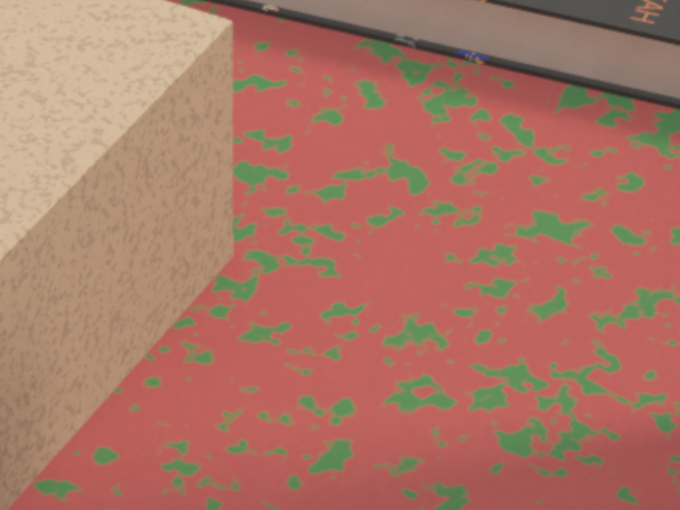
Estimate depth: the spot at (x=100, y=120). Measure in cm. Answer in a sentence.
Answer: The depth of the spot at (x=100, y=120) is 49 centimeters.
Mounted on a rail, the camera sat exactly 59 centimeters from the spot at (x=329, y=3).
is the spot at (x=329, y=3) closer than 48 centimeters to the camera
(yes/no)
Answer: No.
